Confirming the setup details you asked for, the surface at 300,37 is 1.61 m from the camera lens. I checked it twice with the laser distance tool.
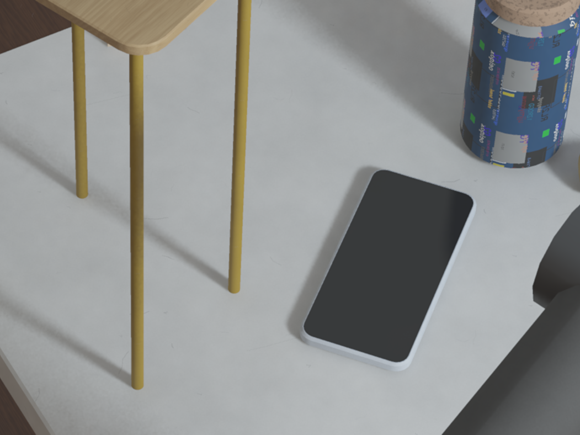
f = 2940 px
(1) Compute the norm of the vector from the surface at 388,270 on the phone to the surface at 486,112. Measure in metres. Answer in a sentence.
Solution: The 3D distance between the surface at 388,270 on the phone and the surface at 486,112 comes to 0.1 meters.
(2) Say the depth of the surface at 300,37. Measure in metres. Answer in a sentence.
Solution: Relative to the camera, the surface at 300,37 sits at a depth of 1.61 meters.
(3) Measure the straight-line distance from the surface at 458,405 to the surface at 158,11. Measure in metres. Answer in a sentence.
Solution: The straight-line distance between the surface at 458,405 and the surface at 158,11 is 0.3 meters.
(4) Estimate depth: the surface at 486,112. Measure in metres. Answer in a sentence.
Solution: In camera coordinates, the surface at 486,112 has a depth of 1.52 meters.
